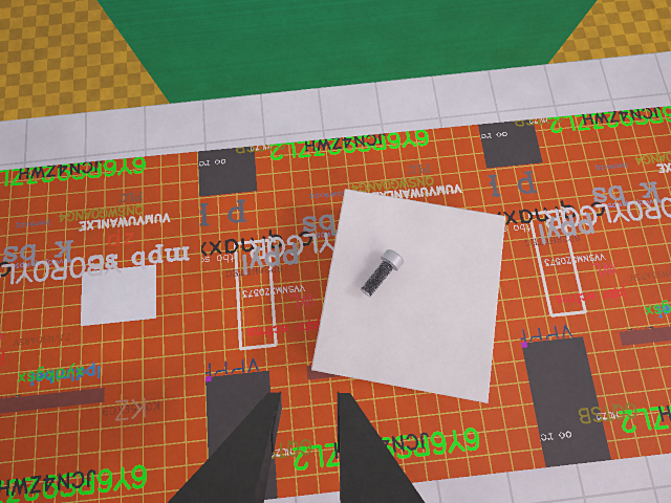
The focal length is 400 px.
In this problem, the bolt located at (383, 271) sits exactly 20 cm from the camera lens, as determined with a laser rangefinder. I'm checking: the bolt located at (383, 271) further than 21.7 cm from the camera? No.
